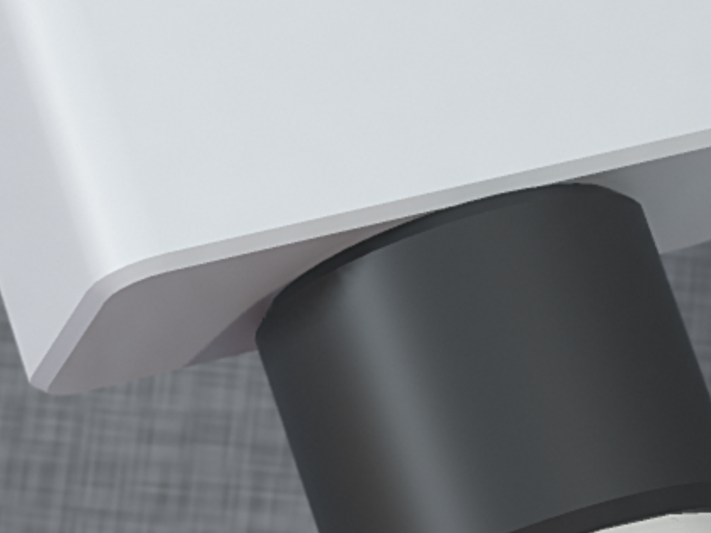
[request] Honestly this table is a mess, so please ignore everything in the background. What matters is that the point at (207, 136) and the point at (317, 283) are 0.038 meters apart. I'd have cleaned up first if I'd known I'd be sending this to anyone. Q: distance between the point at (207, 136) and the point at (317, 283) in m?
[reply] 0.038 meters
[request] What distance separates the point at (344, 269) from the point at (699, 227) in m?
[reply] 0.11 meters
